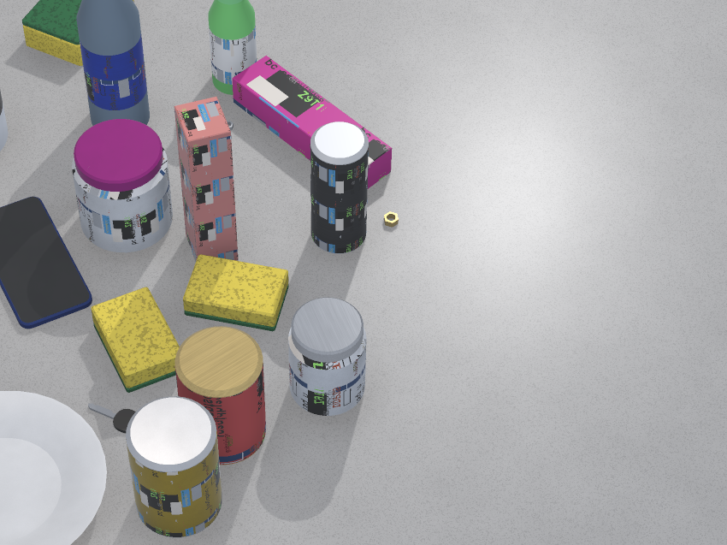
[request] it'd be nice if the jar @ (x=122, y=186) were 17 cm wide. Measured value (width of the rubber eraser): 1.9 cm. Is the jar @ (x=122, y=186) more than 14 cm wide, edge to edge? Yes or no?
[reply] No
